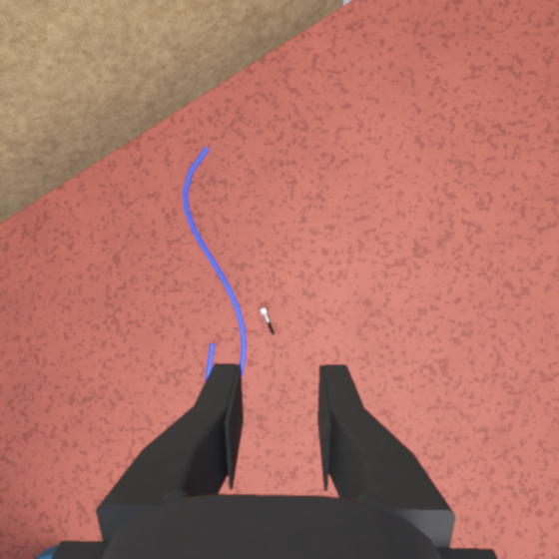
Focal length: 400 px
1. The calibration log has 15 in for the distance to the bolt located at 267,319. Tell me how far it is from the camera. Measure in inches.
15
